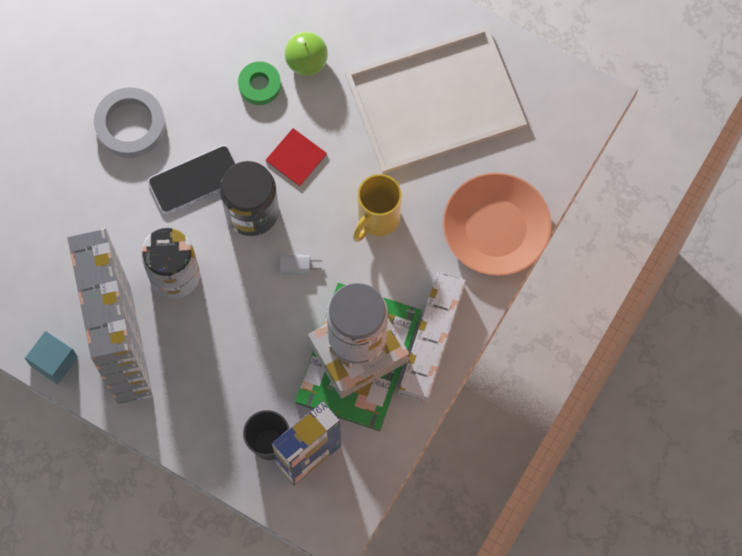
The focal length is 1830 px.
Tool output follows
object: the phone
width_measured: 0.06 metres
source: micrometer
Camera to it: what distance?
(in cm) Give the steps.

True span: about 6.0 cm, as given
Endpoints: (186, 160), (203, 198)
Apparent span = sqrt((203 - 186)^2 + (198 - 160)^2) = 42 px
Depth = focal length * true span / apparent span = 1830 * 6.0 / 42 = 261.4 cm
